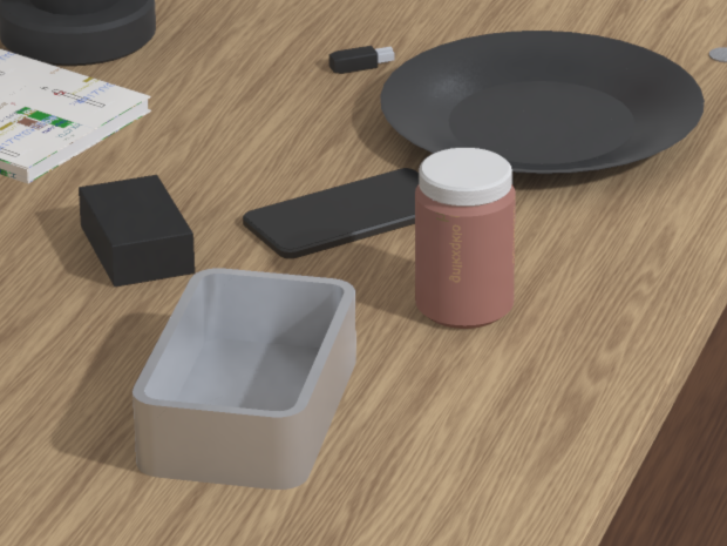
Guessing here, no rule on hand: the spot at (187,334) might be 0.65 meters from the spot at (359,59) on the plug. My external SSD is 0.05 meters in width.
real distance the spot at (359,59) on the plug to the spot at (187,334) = 0.5 meters
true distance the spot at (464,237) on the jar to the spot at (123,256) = 0.26 meters
